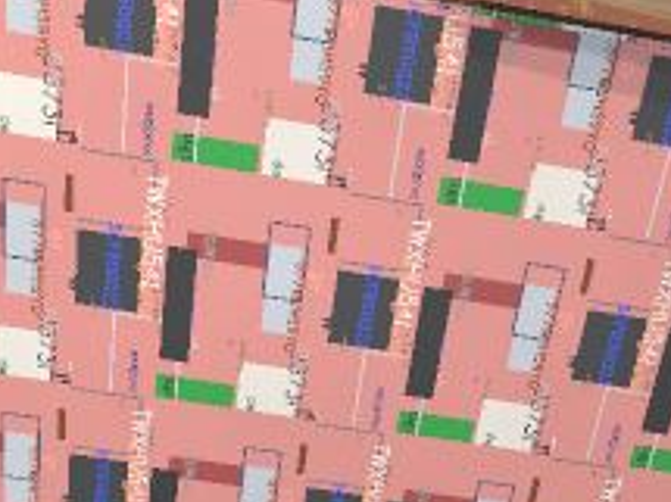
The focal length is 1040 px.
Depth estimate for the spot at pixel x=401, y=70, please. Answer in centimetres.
19.6 centimeters.
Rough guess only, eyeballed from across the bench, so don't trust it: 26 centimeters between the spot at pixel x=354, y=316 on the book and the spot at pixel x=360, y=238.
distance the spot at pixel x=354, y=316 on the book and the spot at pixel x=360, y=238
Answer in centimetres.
1.7 centimeters.
